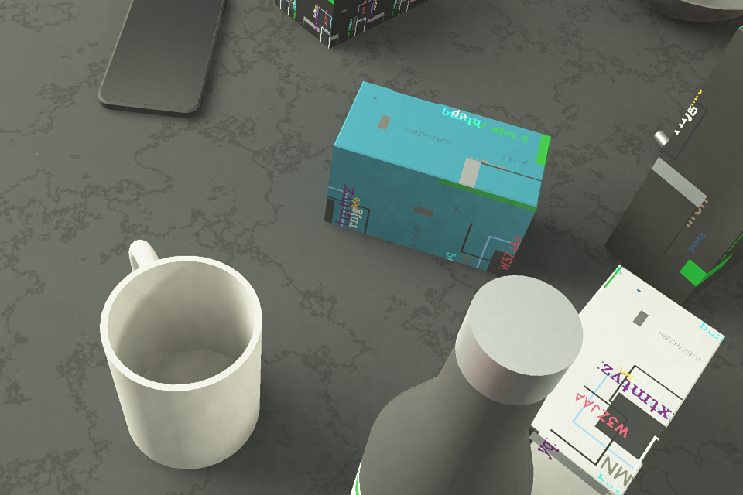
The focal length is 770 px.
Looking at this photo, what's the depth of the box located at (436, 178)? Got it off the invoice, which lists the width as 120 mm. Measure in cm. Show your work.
Actual size = 12.0 cm, as given
Edge pixels: (333, 149), (536, 209)
Size in pixels = √((536 − 333)² + (209 − 149)²) = 212 px
Distance = focal length × actual size / size in pixels = 770 × 12.0 / 212 = 43.6 cm
